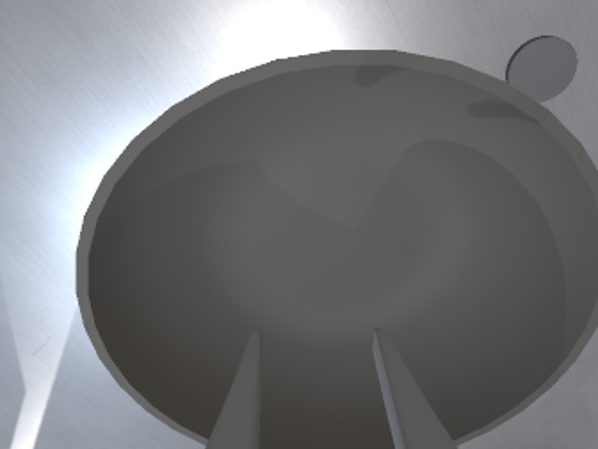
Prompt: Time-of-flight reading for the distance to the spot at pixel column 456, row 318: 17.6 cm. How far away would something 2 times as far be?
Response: 35.2 cm.

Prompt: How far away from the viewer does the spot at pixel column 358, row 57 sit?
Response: 9.5 cm.

